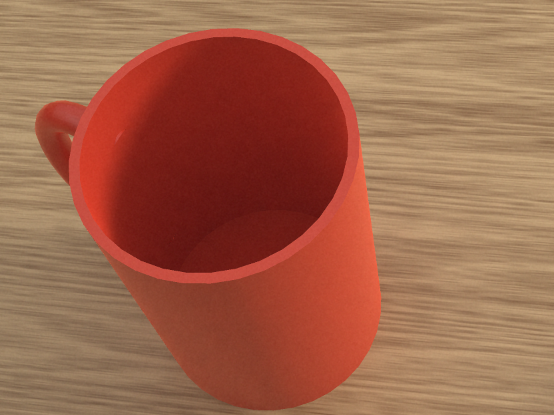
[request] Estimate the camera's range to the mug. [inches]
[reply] ~15 inches
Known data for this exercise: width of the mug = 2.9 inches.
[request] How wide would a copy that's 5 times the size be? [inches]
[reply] 14.5 inches
